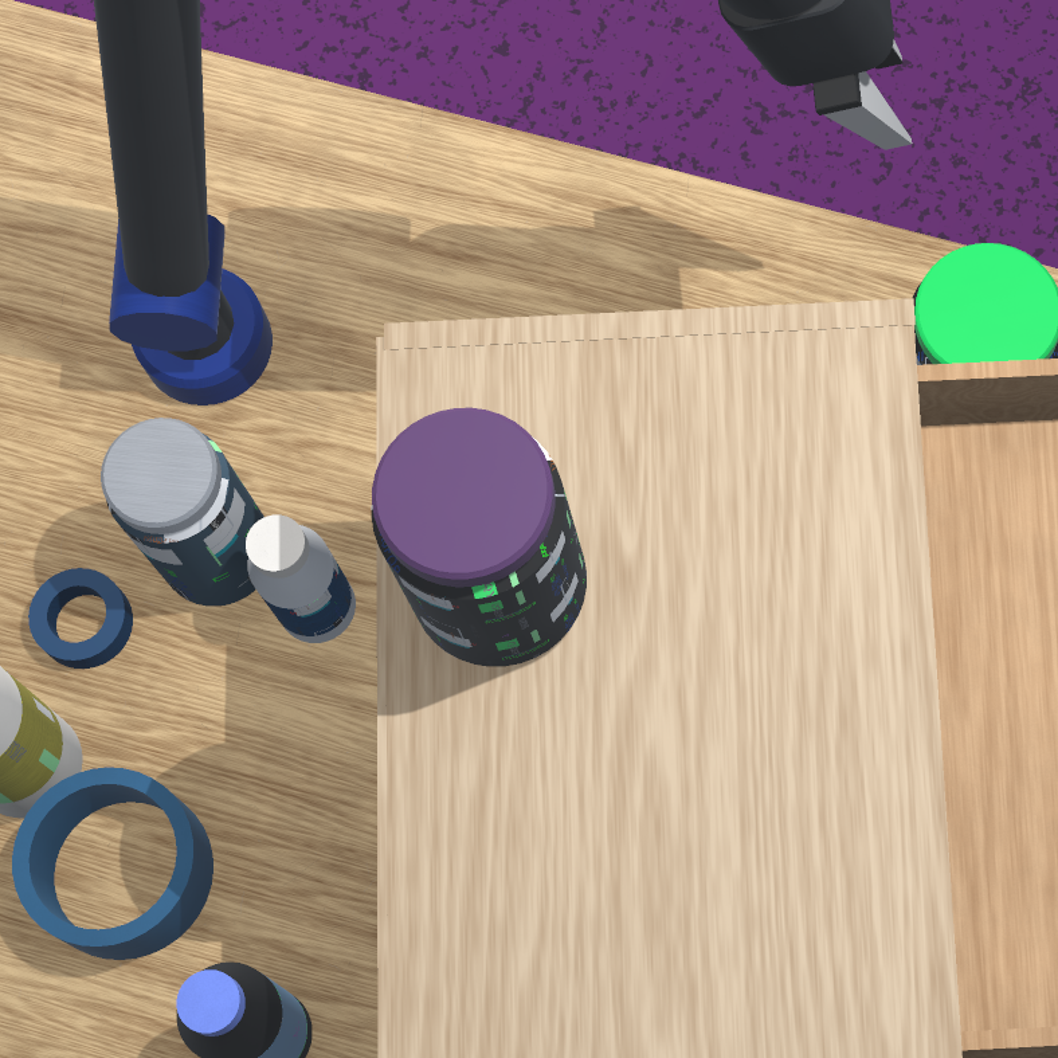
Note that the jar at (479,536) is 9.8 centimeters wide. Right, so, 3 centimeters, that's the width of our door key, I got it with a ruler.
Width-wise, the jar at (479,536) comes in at 9.8 centimeters.
